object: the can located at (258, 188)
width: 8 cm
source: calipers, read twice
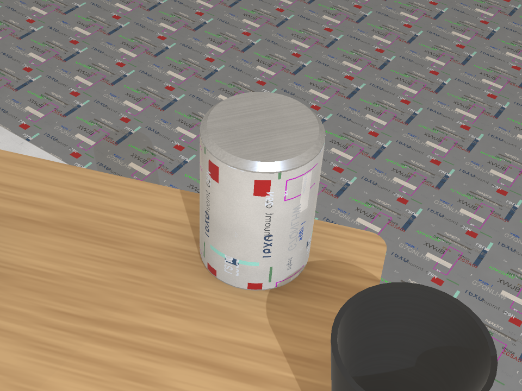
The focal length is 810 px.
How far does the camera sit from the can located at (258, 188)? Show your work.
Physical size = 8.0 cm, as given
Endpoints: (199, 191), (317, 191)
Size in the image = 317 - 199 = 118 px
Depth = focal length * physical size / size in the image = 810 * 8.0 / 118 = 54.9 cm
